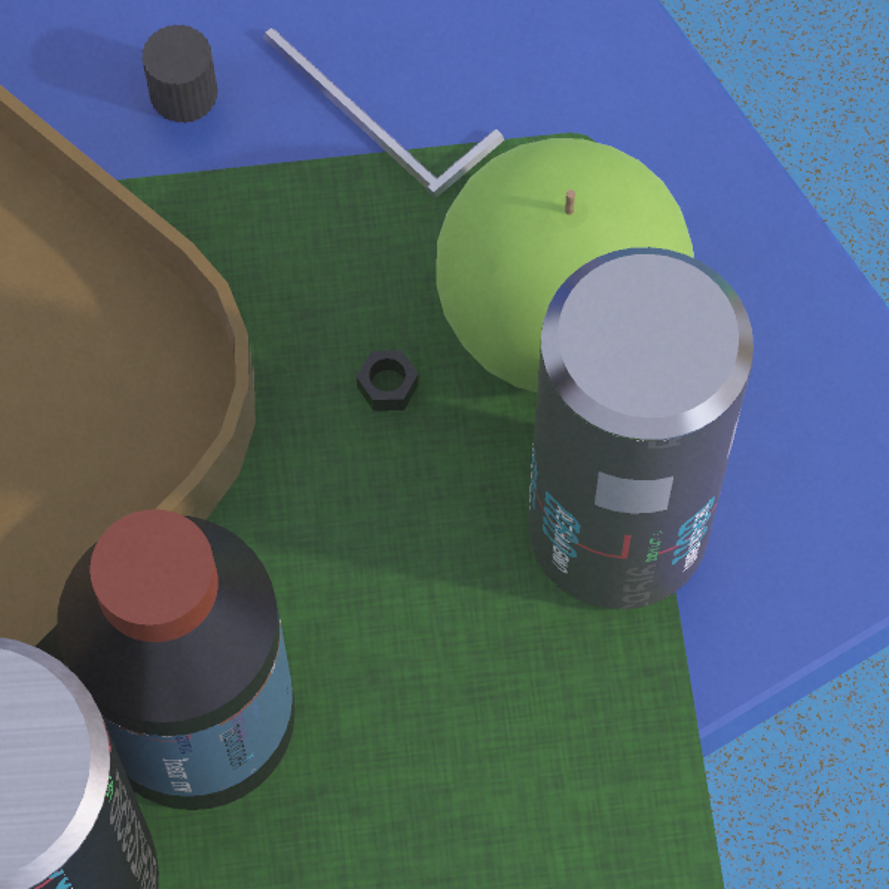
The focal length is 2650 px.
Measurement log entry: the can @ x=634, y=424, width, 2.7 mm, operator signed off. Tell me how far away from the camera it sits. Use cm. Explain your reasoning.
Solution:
2.7 mm can't be right, so I'll go by the picture.
Real span ~ 5.1 cm
Edges: (535, 417), (731, 439)
Span in pixels = sqrt((731 - 535)**2 + (439 - 417)**2) = 197 px
Distance from the camera = focal length * real span / span in pixels = 2650 * 5.1 / 197 = 68.6 cm
